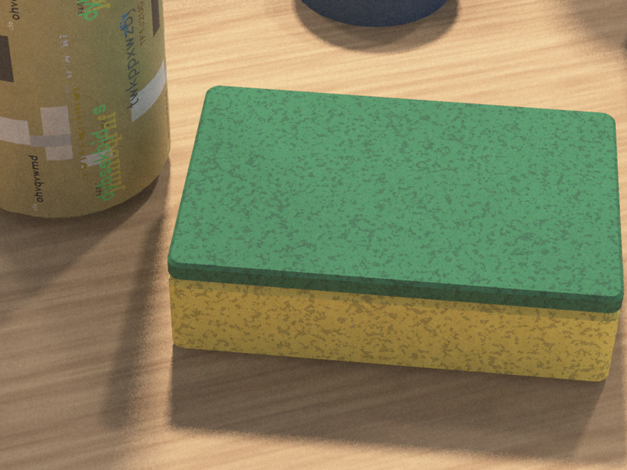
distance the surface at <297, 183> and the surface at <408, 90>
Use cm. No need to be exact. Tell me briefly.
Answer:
Roughly 9 cm.
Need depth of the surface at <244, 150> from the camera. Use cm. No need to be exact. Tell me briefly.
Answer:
Close to 46 cm.
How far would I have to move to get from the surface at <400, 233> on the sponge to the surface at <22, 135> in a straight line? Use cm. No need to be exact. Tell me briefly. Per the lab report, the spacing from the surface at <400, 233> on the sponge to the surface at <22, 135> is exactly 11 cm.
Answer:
It's 11 cm, as stated.
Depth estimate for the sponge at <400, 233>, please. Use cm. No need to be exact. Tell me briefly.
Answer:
Depth: 45 cm.
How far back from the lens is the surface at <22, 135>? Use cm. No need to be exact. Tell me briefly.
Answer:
47 cm from the camera.
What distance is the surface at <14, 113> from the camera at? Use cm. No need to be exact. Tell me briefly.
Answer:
47 cm from the camera.
